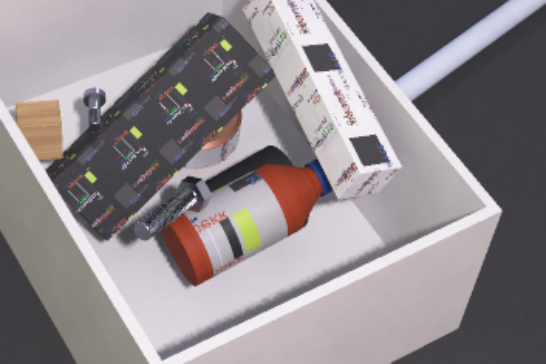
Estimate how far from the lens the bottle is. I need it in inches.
44.3 inches

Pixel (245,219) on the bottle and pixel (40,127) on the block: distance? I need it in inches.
7.7 inches

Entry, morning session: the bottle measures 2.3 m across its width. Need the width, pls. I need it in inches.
I think there's been a mix-up: it looks like 2.3 inches, not 2.3 m.

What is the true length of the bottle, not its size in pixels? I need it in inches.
5.5 inches

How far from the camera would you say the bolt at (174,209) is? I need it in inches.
43.1 inches

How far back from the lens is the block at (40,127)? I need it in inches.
46.8 inches

